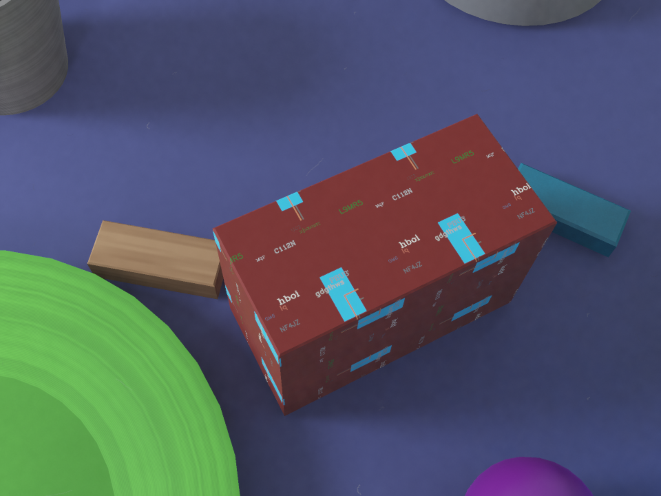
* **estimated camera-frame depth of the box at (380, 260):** 12.1 inches.
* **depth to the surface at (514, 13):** 18.1 inches.
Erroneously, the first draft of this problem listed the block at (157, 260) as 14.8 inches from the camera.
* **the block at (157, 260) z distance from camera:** 14.9 inches.
